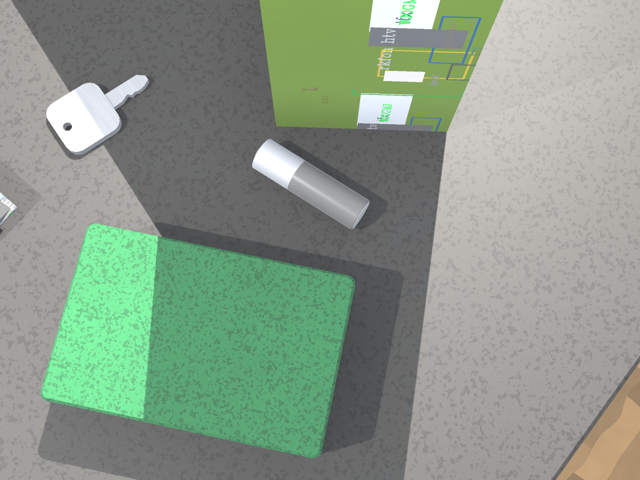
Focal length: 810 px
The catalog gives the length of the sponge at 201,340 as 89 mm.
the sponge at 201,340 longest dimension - 89 mm
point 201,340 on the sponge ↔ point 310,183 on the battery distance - 66 mm
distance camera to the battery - 281 mm
